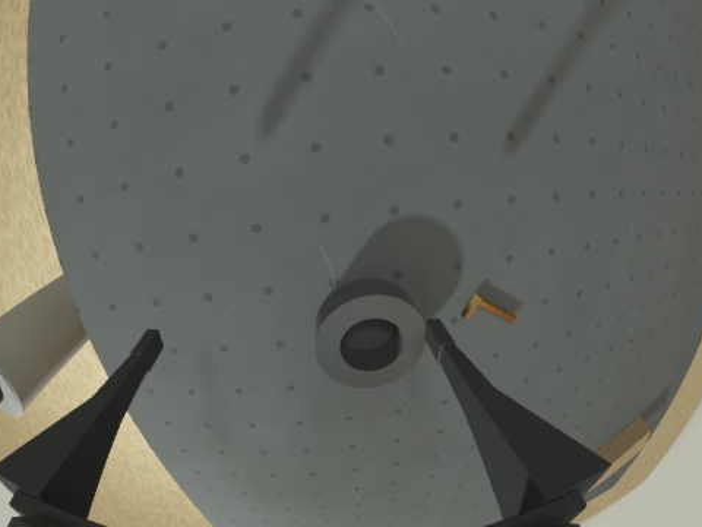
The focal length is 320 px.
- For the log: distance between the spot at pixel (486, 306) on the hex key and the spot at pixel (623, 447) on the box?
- 14.2 inches
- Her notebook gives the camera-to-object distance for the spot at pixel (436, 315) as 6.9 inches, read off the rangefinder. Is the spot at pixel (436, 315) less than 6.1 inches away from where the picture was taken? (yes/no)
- no
